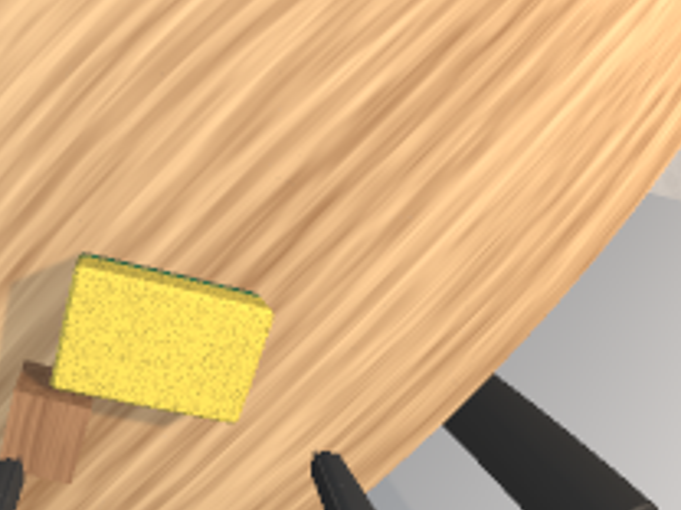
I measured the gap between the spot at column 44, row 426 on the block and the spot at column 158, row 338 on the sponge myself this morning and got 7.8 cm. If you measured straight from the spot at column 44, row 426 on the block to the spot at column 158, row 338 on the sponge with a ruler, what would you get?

7.8 cm

